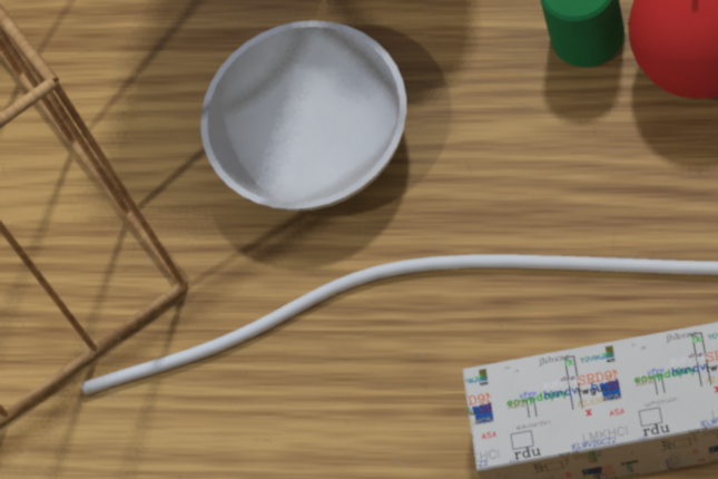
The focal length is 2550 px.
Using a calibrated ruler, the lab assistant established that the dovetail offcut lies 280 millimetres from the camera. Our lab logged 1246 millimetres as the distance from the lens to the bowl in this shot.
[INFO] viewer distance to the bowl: 1246 millimetres
